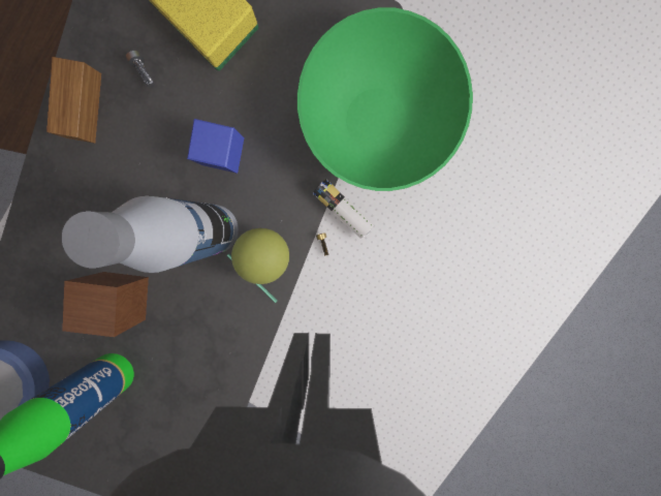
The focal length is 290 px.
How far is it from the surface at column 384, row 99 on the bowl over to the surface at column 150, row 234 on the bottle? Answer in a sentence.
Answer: In the real scene, the surface at column 384, row 99 on the bowl and the surface at column 150, row 234 on the bottle are separated by 25.6 cm, point to point.
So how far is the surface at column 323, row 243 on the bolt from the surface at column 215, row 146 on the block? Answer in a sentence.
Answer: The distance from the surface at column 323, row 243 on the bolt to the surface at column 215, row 146 on the block is 14.3 cm.
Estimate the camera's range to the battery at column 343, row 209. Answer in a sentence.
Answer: The battery at column 343, row 209 has a depth from the camera of 30.2 cm.
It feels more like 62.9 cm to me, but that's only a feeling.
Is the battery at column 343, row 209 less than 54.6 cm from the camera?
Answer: yes
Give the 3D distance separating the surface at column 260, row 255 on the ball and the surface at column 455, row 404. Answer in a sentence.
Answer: From the surface at column 260, row 255 on the ball to the surface at column 455, row 404 it is 28.8 cm.
